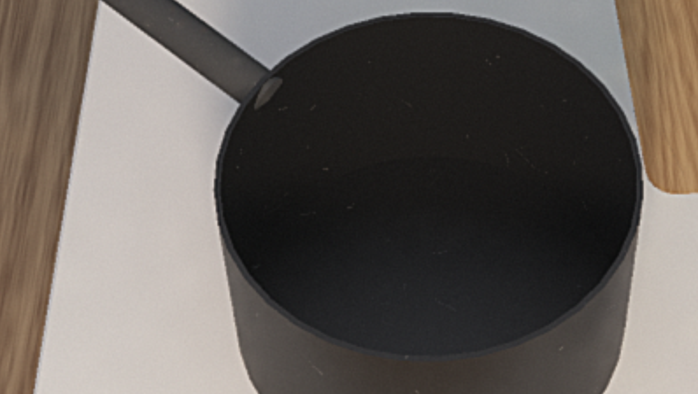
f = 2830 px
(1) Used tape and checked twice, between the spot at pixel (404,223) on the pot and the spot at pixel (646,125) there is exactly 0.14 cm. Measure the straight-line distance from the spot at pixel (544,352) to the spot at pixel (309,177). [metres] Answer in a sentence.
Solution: It comes to 0.21 m.
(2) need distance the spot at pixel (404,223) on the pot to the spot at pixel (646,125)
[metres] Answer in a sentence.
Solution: It looks closer to 0.14 m, so I'd double-check that 0.14 cm.
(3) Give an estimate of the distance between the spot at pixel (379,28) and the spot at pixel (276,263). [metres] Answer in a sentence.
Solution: My estimate is 0.14 m.
